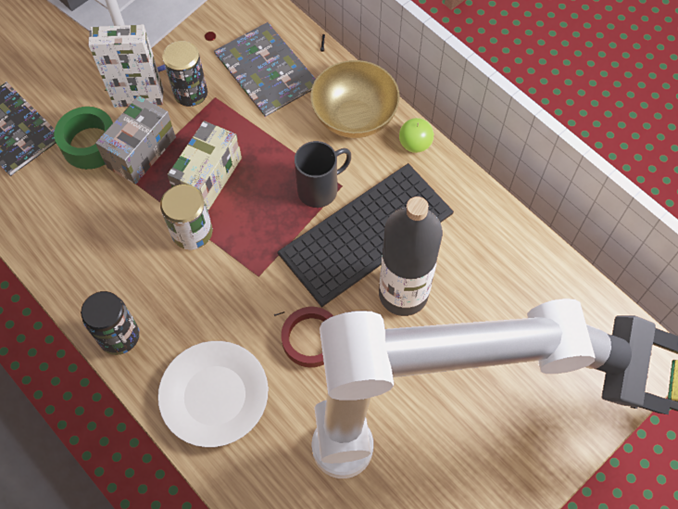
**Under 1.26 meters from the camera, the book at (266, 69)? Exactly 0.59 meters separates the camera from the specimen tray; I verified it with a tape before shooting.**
Nope

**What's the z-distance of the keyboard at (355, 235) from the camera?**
1.52 meters

